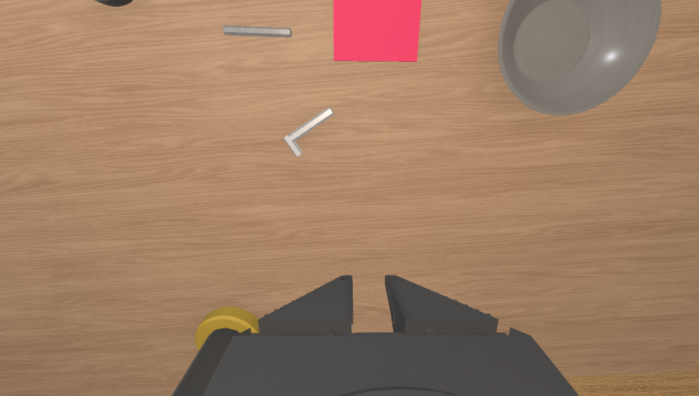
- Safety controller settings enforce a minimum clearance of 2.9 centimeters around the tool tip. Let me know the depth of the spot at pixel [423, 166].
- 32 centimeters.
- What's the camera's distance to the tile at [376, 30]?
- 27.6 centimeters.
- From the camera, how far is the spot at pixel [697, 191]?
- 32.7 centimeters.
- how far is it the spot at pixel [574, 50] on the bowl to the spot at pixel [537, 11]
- 5.5 centimeters.
